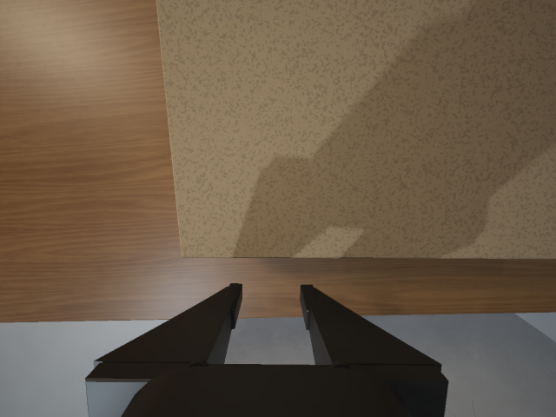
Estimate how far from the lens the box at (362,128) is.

10.6cm

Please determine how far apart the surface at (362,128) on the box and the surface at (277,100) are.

3.7cm

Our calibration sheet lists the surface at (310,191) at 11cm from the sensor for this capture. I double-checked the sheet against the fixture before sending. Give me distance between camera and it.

11cm

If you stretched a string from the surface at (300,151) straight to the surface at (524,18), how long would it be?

9.4cm

